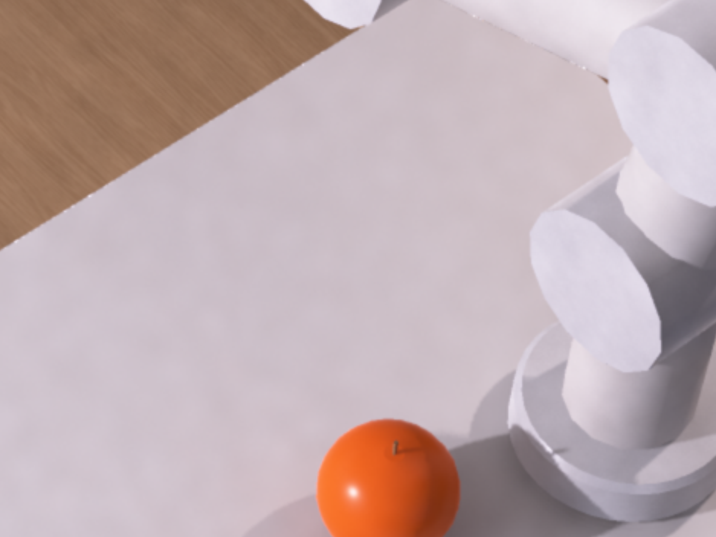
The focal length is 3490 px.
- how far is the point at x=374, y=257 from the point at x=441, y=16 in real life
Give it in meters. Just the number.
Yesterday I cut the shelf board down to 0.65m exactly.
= 0.19
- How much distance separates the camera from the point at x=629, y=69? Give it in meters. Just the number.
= 1.67
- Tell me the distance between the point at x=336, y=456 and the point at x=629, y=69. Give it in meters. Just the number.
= 0.31
